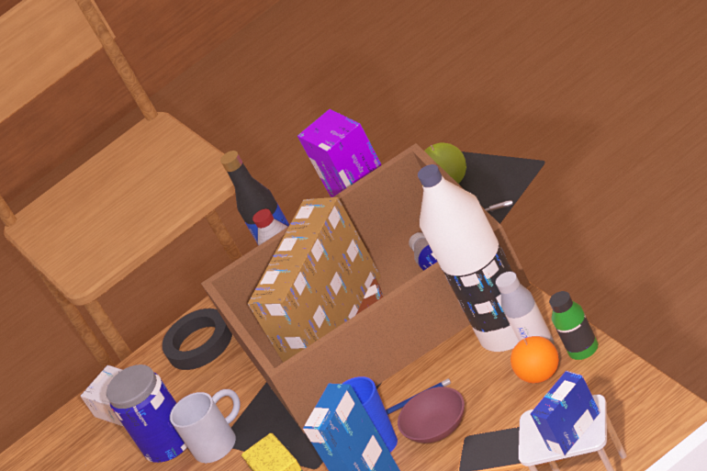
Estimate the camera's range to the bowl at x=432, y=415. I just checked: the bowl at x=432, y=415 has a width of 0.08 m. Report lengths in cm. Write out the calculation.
True size = 8.0 cm (given)
Edge pixels: (409, 438), (457, 390)
Size in the image = √((457 - 409)² + (438 - 390)²) = 68 px
Focal length ≈ 2110 px
Depth = focal length × true size / size in the image = 2110 × 8.0 / 68 = 248.2 cm
